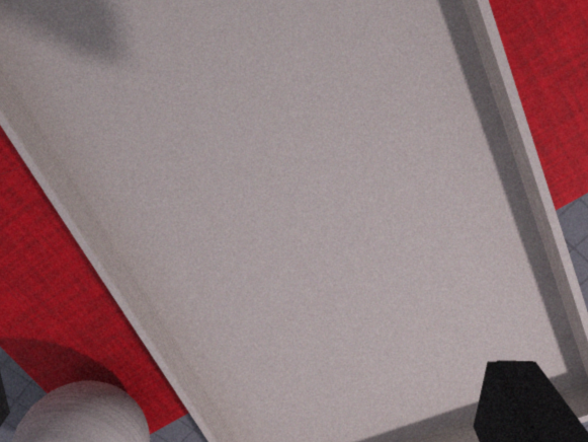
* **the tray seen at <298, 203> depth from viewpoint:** 24.7 cm
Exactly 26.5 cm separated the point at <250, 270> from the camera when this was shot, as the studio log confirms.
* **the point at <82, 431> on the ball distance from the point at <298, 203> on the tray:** 14.8 cm
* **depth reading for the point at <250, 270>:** 26.5 cm
